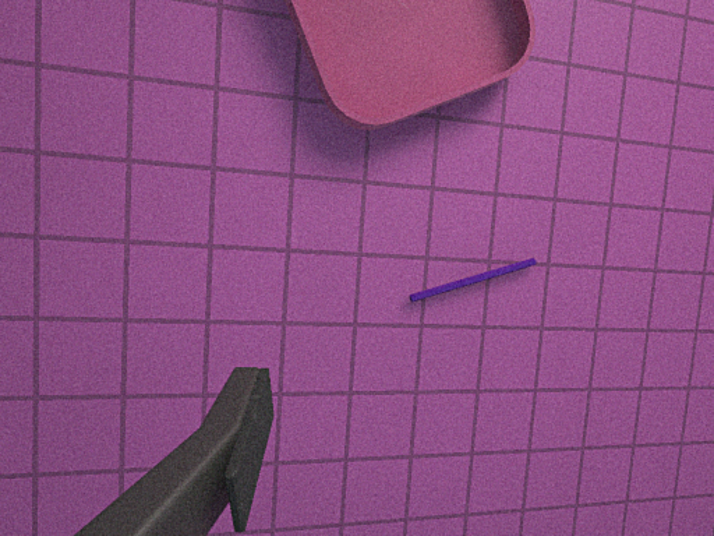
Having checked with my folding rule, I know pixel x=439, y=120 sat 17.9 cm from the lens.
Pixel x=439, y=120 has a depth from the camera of 17.9 cm.
